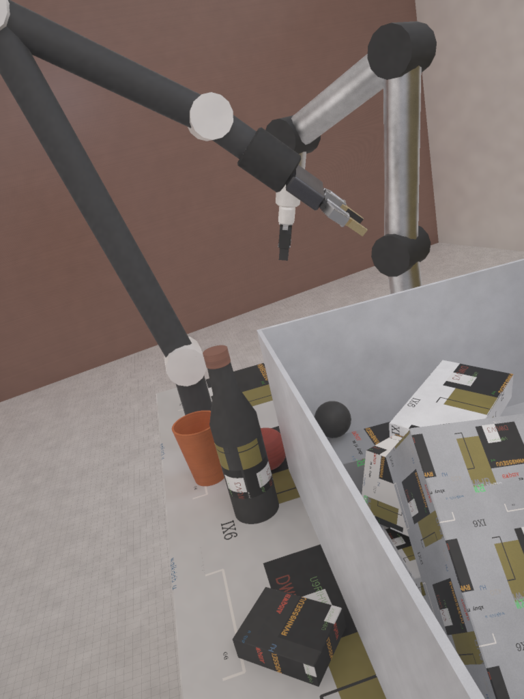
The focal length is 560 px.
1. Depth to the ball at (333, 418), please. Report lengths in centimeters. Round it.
69 cm
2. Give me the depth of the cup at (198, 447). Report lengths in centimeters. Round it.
78 cm
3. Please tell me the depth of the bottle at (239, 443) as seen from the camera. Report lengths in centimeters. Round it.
67 cm
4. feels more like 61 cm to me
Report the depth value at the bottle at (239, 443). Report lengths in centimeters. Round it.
67 cm
